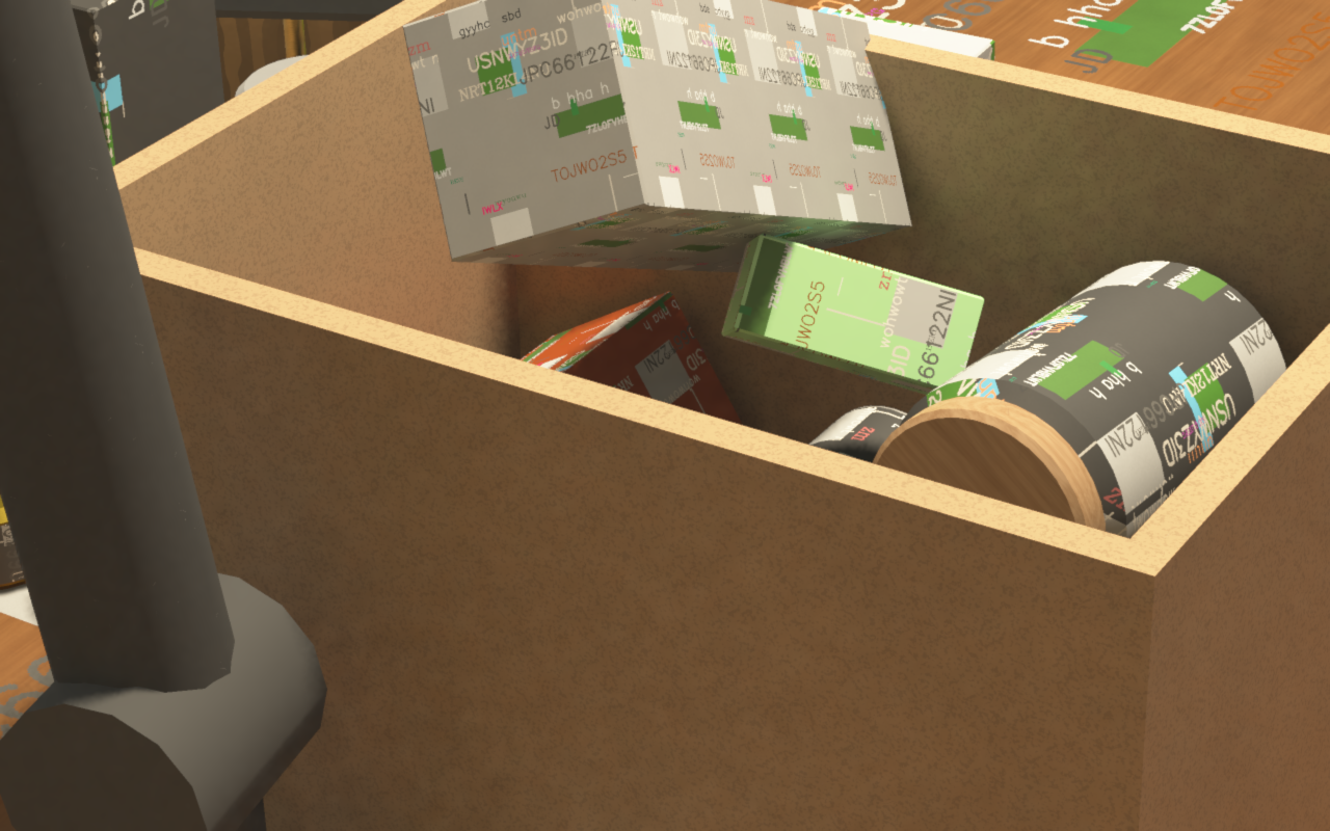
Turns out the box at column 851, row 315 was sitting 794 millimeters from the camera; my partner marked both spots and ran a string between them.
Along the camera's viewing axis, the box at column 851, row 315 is 794 millimeters out.
